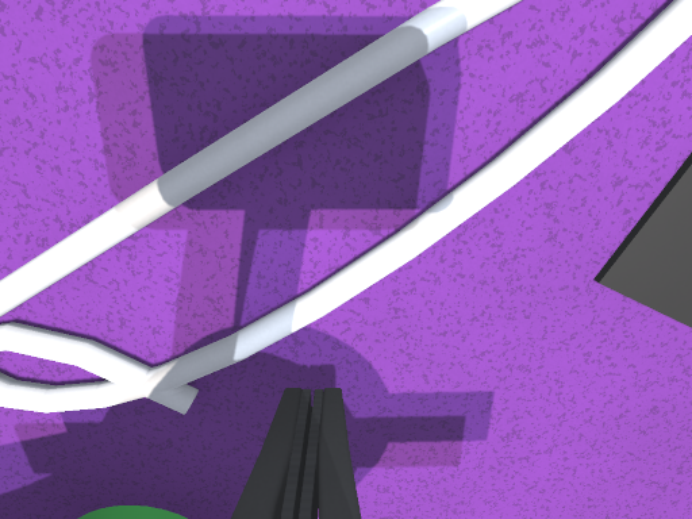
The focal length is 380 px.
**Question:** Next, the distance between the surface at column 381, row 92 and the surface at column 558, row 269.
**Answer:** 2.4 inches.

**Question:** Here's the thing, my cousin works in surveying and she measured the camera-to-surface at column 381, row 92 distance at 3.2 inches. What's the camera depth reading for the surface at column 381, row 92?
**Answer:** 3.2 inches.

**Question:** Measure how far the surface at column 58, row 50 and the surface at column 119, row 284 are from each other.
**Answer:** 2.1 inches.

